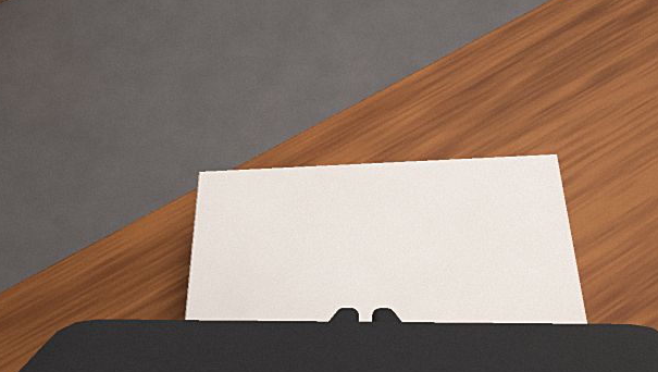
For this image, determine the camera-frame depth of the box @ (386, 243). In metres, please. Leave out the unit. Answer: 0.313
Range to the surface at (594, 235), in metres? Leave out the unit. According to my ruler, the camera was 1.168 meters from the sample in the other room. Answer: 0.356
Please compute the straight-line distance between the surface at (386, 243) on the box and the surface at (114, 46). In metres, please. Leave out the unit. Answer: 1.06
